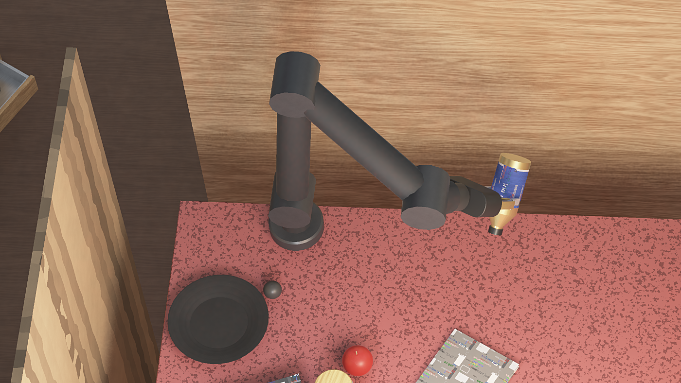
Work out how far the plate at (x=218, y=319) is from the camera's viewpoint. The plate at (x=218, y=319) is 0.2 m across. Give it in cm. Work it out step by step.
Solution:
Actual size ≈ 20.0 cm (given)
Edge pixels: (168, 319), (268, 319)
Size in the image = 268 − 168 = 100 px
Focal length ≈ 2540 px
Distance from the camera = focal length × actual size / size in the image = 2540 × 20.0 / 100 = 508.0 cm
